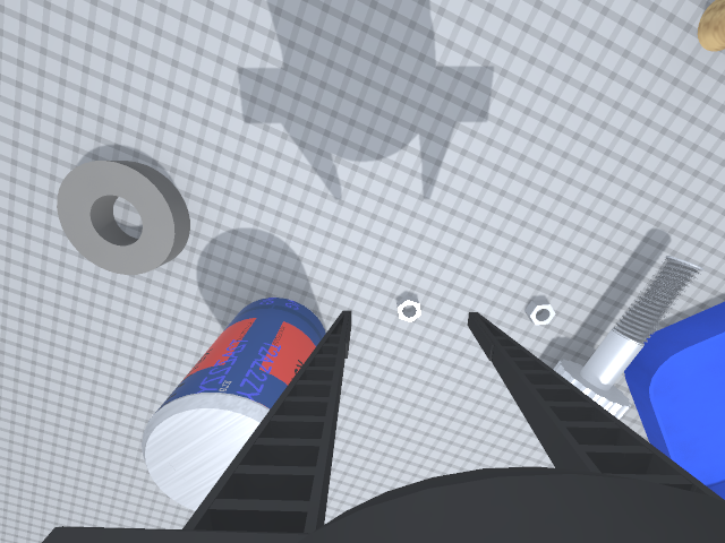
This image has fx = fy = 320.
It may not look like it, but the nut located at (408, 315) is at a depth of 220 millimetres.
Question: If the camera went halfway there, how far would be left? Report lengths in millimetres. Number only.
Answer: 110

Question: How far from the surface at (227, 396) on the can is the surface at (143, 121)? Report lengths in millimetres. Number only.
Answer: 167

